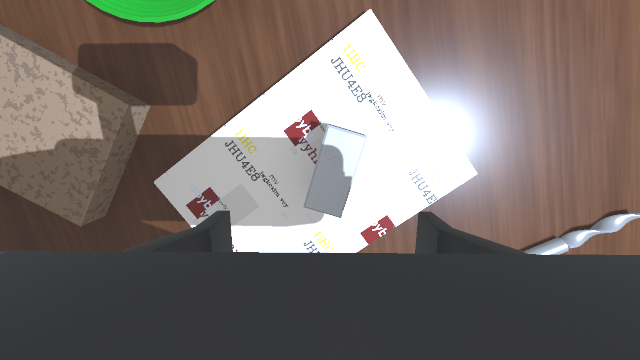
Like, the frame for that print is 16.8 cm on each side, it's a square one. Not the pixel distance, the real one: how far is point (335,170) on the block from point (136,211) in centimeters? 17 cm
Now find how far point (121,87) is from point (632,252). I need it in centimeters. 40.9 cm
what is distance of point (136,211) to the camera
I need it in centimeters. 24.2 cm
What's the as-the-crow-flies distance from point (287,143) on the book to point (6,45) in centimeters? 19.1 cm
